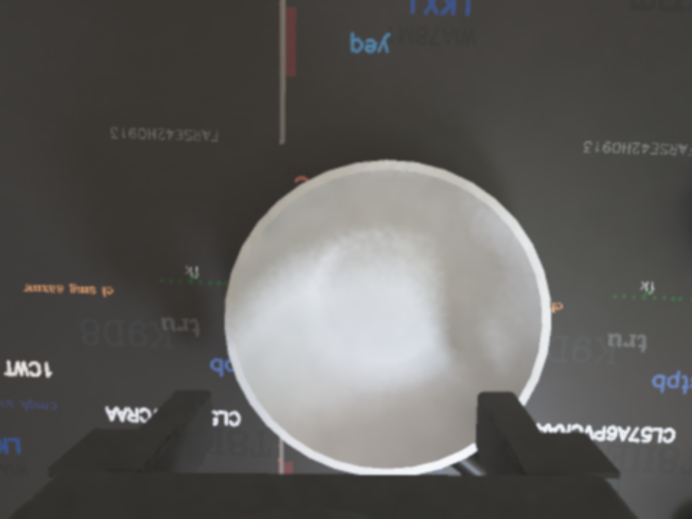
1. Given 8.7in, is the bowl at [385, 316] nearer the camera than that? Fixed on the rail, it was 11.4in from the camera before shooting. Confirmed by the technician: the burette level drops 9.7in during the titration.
no
